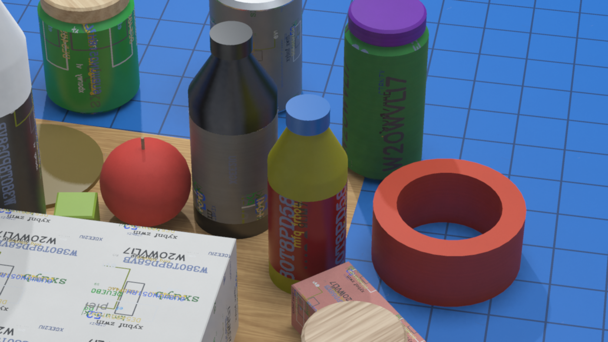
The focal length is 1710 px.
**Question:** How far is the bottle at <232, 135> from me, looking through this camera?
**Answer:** Approx. 47.6 in

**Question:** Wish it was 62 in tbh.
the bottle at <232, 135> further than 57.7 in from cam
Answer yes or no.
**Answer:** No

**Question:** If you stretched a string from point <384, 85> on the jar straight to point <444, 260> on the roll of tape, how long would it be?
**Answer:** Approx. 5.9 in

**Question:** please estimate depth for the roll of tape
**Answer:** Approx. 46.7 in

